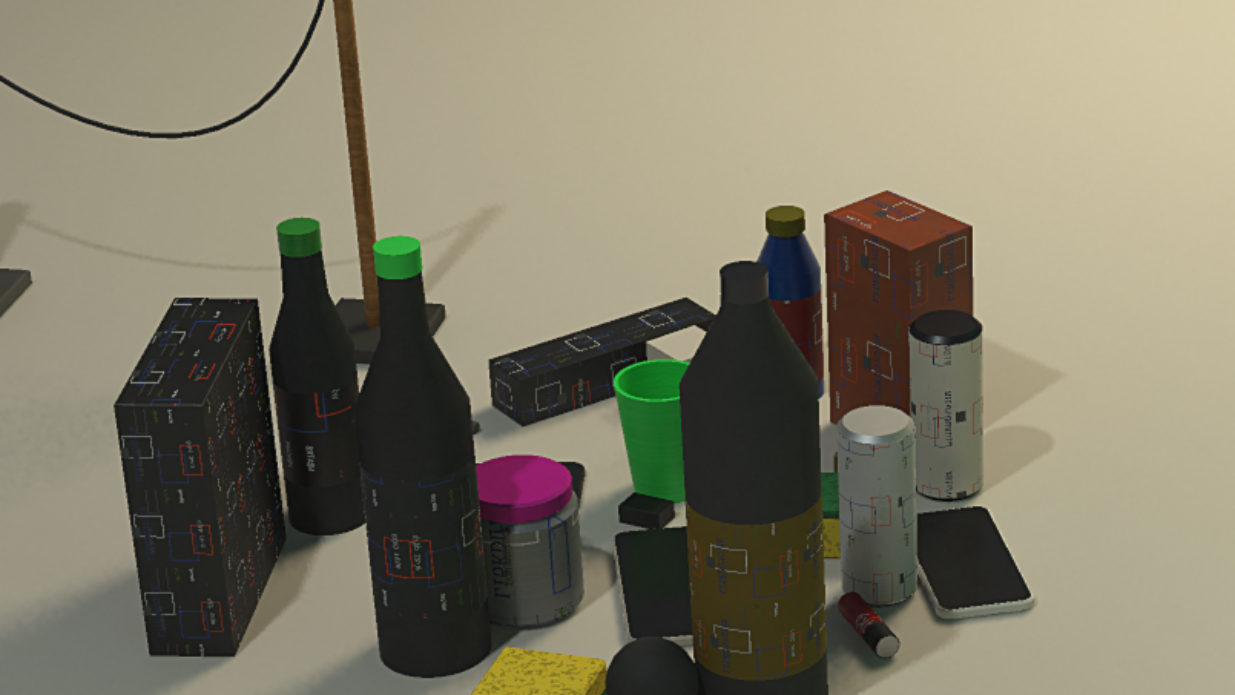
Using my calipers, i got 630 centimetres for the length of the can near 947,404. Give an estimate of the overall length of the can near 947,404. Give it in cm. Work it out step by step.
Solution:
630 centimetres can't be right, so I'll go by the picture.
Depth ≈ 248.2 cm
Opposite edges: (946, 310), (946, 500)
Size in the image = 500 - 310 = 190 px
Focal length ≈ 3420 px
Physical size = depth * size in the image / focal length = 248.2 * 190 / 3420 = 13.8 cm
